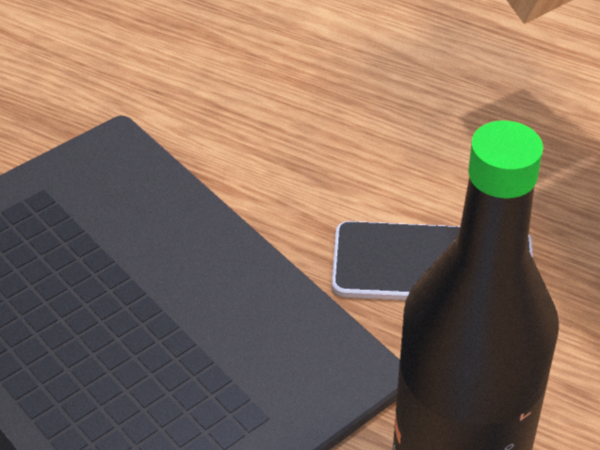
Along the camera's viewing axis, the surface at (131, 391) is 774 millimeters out.
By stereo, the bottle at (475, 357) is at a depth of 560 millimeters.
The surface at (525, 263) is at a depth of 548 millimeters.
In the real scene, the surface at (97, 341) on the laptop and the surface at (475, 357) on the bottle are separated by 323 millimeters, point to point.
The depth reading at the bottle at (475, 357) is 560 millimeters.
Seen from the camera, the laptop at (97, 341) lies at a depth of 803 millimeters.
